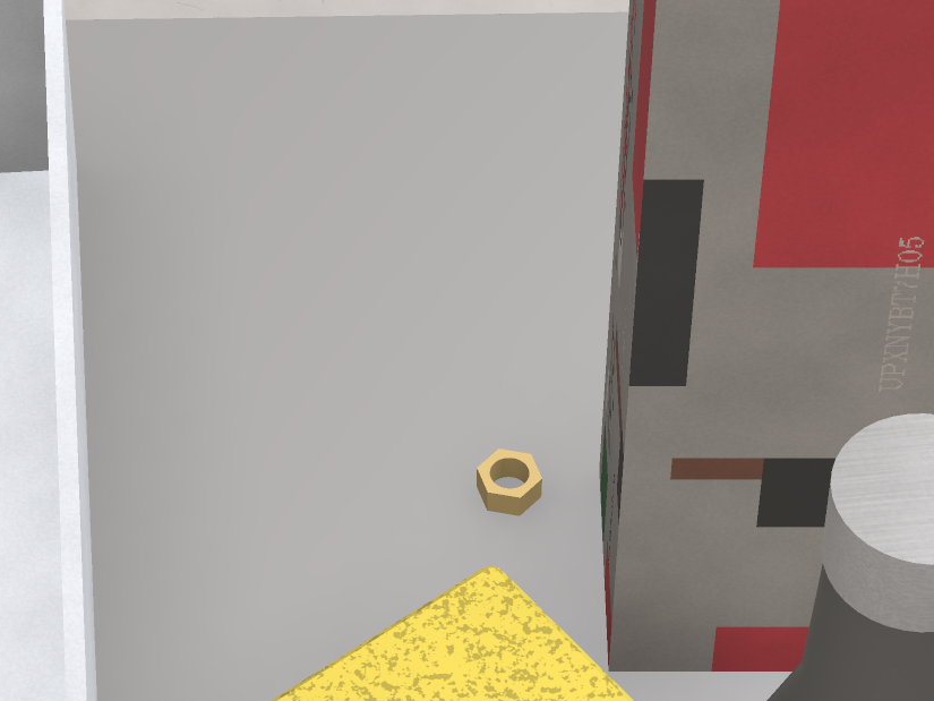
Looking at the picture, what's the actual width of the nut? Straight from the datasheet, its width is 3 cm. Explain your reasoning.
Real size = 3.0 cm (given)
So the width is 3.0 cm.
